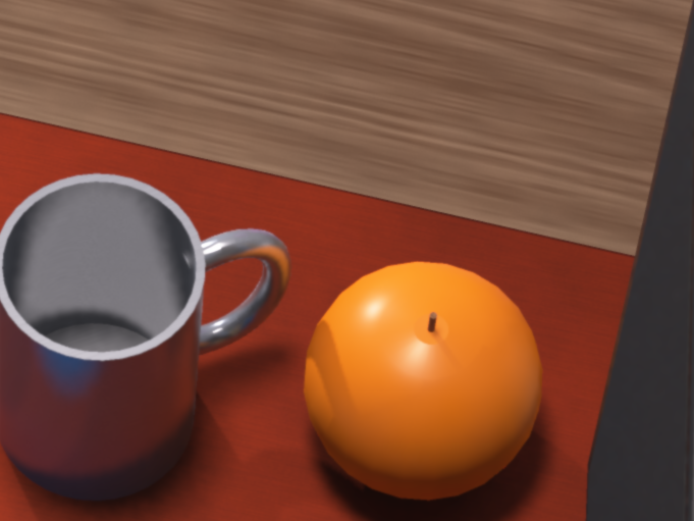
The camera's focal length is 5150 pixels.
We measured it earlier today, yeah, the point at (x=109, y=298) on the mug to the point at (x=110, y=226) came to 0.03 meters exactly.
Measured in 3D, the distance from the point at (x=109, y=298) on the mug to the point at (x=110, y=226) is 0.03 meters.
